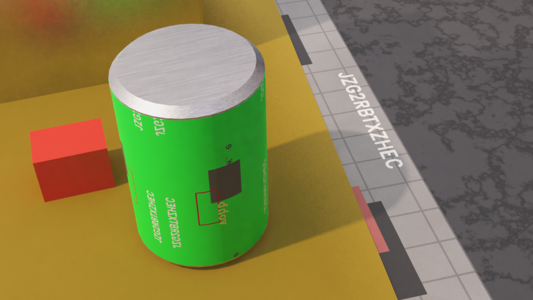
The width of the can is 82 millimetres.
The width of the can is 82 millimetres.
